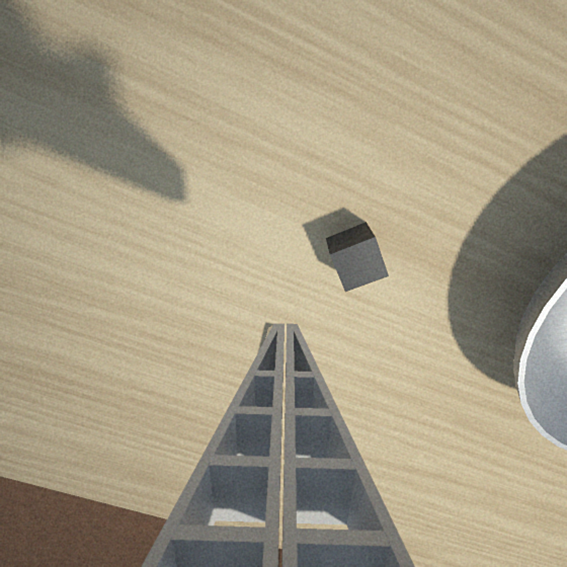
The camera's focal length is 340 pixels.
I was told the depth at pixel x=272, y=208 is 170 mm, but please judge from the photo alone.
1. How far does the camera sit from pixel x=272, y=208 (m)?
about 0.191 m
